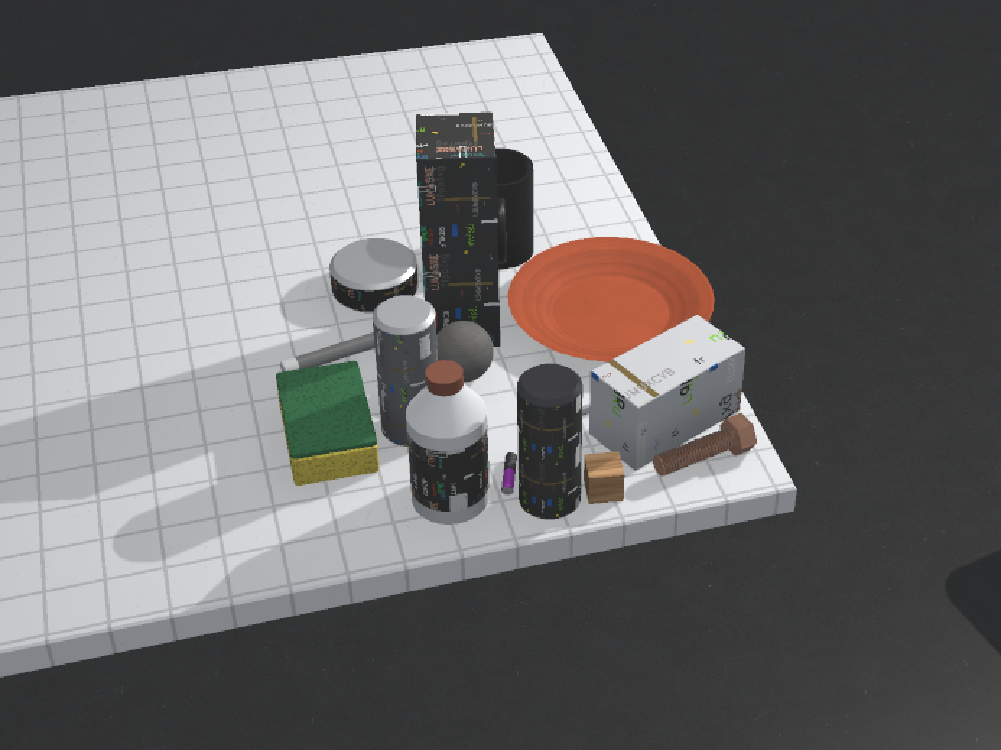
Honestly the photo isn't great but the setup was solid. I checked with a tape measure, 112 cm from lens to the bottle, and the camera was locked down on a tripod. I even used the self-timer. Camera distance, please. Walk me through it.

Distance = 112.0 cm (from the question)
Answer: 112.0 cm
